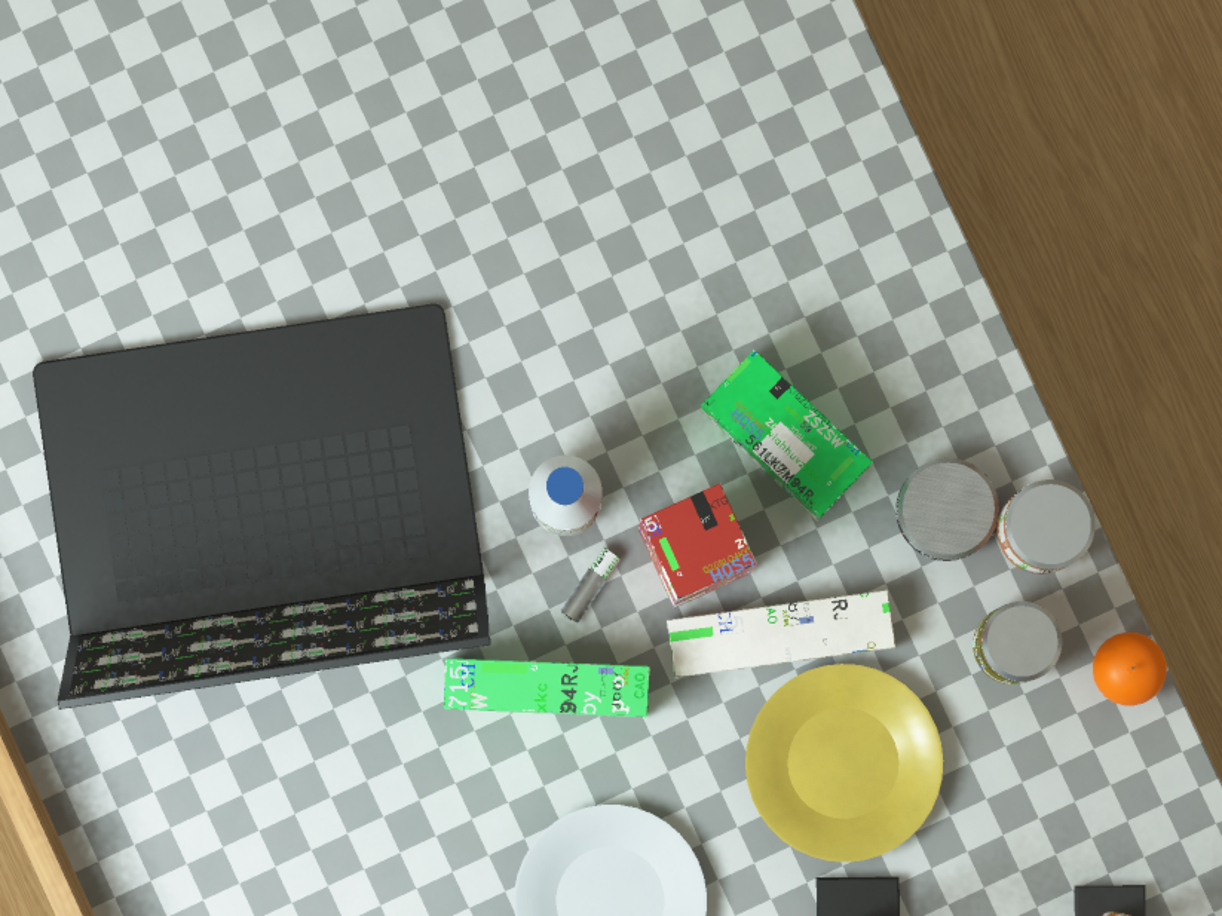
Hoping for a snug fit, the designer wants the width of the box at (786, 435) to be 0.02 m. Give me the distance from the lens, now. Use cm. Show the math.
True size ~ 6.5 cm
Endpoints: (758, 463), (812, 406)
Size in pixels = sqrt((812 - 758)**2 + (463 - 406)**2) = 79 px
Focal length ~ 5840 px
Distance from the camera = focal length * true size / size in pixels = 5840 * 6.5 / 79 = 480.5 cm
